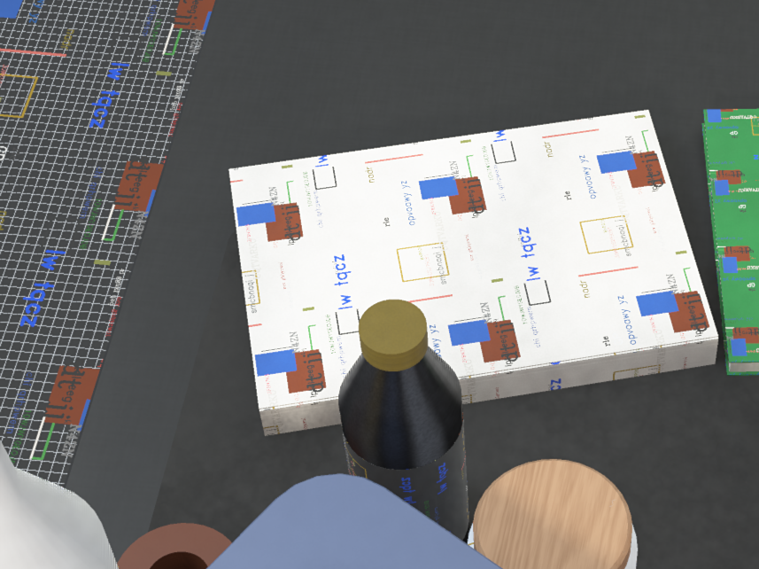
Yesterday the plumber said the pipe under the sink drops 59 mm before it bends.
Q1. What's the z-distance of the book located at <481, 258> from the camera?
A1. about 1033 mm

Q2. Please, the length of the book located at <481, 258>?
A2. about 247 mm

